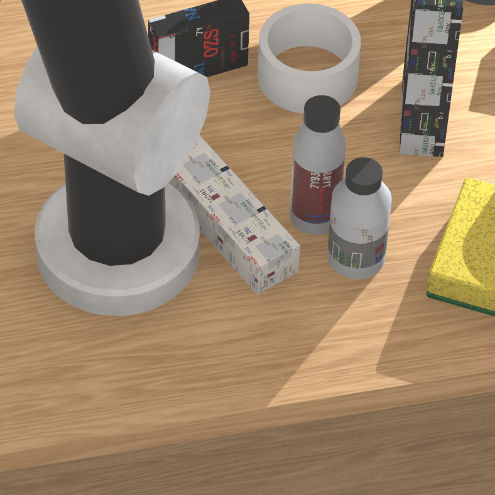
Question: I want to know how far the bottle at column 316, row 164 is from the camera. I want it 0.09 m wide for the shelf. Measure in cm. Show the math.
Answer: Real size: about 4.3 cm
Opposite edges: (293, 163), (343, 166)
Size in pixels = sqrt((343 - 293)^2 + (166 - 163)^2) = 50 px
Focal length: about 2300 px
Distance = focal length * real size / size in pixels = 2300 * 4.3 / 50 = 197.8 cm
